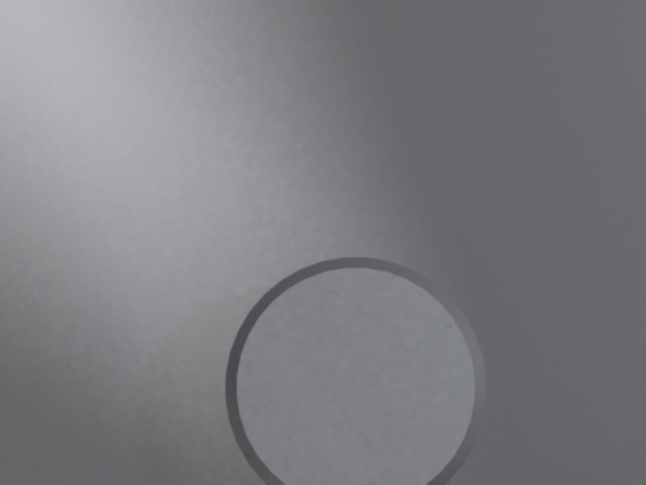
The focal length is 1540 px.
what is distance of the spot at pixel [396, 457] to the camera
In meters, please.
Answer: I'd estimate 0.493 meters.
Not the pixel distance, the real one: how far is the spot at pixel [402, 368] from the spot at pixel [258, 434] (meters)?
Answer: ~0.051 meters
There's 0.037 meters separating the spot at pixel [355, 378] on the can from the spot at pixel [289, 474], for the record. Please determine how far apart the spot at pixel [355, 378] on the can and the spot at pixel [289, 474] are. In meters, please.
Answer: Straight line: 0.037 meters.
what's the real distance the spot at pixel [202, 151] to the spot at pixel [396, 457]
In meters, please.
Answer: Straight line: 0.13 meters.
